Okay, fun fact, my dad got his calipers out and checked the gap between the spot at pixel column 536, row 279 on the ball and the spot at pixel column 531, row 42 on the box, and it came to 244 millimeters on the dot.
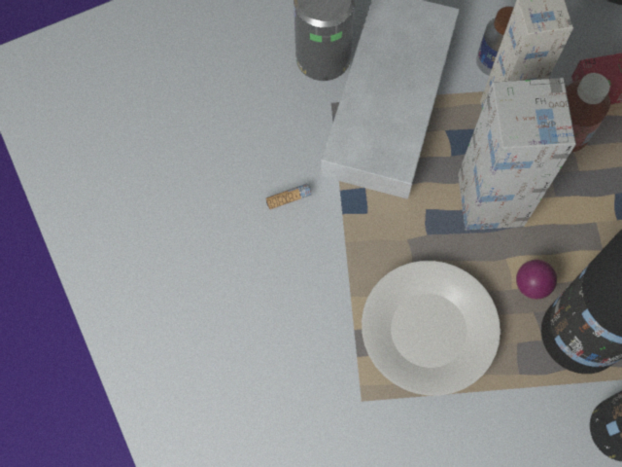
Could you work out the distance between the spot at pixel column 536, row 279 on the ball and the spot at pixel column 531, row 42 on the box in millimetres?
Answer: 244
